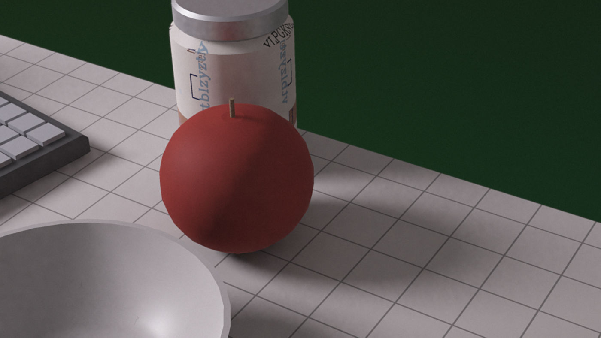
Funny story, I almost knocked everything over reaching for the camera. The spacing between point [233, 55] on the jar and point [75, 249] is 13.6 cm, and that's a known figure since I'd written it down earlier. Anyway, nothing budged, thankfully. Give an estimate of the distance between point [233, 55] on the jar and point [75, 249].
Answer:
13.6 cm
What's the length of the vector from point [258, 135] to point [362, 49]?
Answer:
232.4 cm
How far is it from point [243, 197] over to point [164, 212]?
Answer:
9.2 cm
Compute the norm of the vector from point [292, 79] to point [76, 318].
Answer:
18.9 cm
